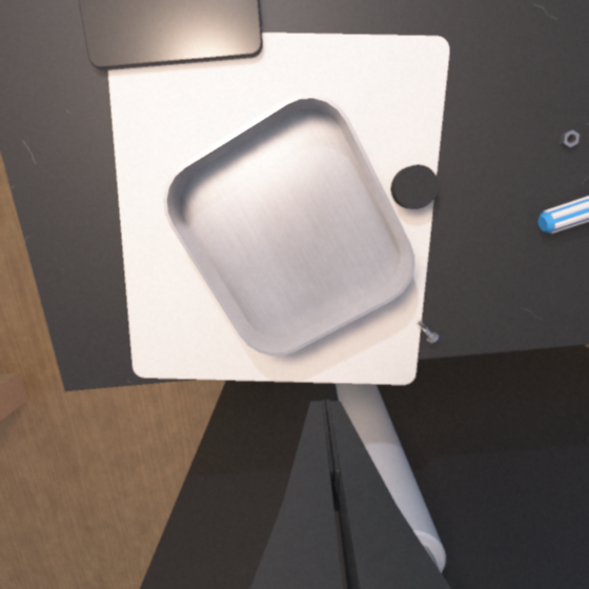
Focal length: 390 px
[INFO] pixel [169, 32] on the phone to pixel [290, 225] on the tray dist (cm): 20
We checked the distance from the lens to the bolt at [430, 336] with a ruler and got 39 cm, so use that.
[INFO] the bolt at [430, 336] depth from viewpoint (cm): 39
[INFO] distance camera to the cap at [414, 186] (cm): 34.7
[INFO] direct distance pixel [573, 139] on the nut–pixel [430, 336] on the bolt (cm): 21.9
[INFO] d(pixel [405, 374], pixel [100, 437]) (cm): 143.1
